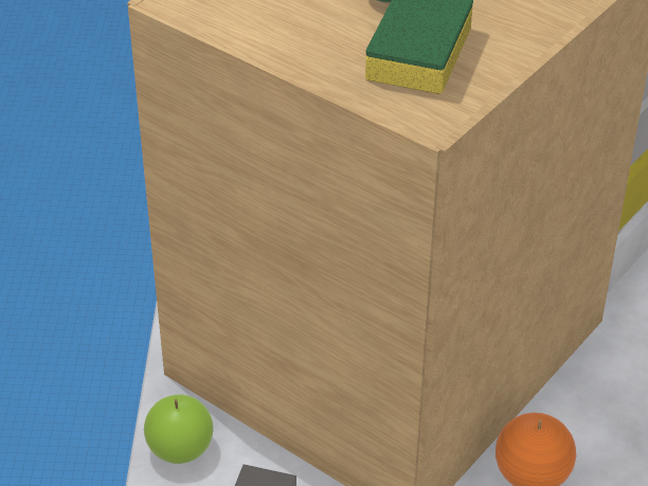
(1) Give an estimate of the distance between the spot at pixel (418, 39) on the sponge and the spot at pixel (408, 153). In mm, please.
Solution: approx. 90 mm
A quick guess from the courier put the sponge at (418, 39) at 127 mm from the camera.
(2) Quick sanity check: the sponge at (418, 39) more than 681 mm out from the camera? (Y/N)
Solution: Y
